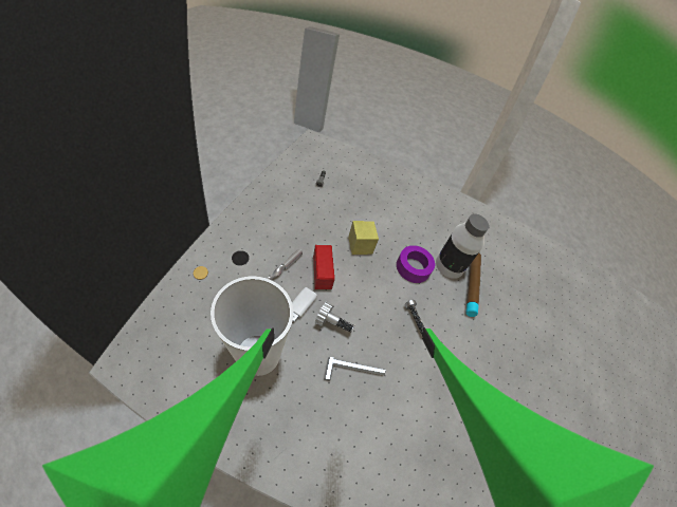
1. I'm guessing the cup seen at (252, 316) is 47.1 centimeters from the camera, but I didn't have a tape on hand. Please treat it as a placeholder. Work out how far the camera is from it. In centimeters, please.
About 34.3 centimeters.
